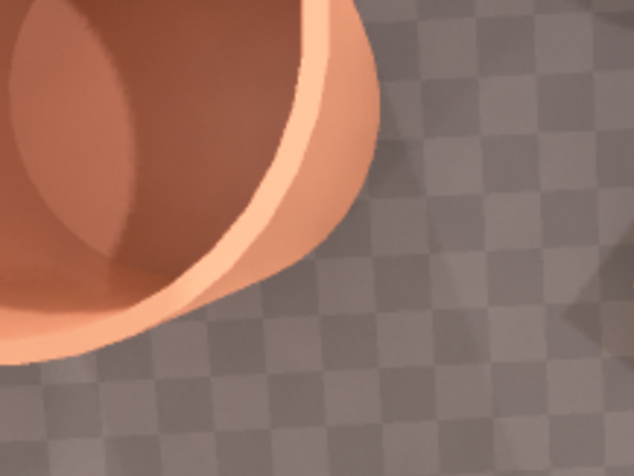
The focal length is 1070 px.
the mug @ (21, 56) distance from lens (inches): 9
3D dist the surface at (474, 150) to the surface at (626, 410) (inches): 3
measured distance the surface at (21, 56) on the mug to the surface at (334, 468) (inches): 4
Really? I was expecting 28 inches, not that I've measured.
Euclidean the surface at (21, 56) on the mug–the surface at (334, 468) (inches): 4
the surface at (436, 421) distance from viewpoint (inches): 9
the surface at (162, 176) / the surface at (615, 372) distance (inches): 4
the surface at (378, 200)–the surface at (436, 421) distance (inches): 2
